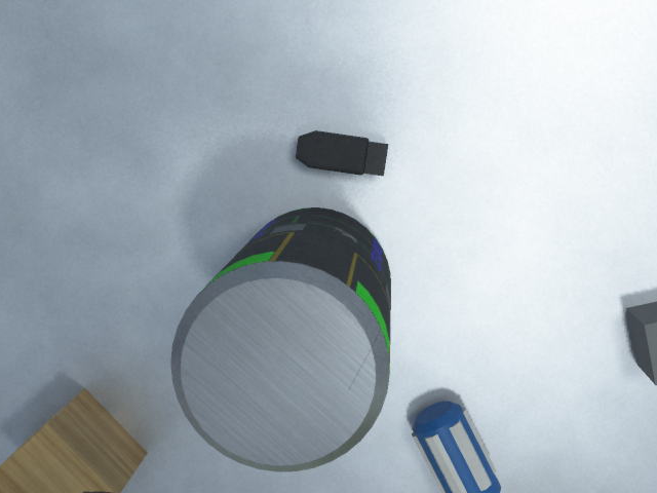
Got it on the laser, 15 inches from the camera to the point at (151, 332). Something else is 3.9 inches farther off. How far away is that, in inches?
18.9 inches.
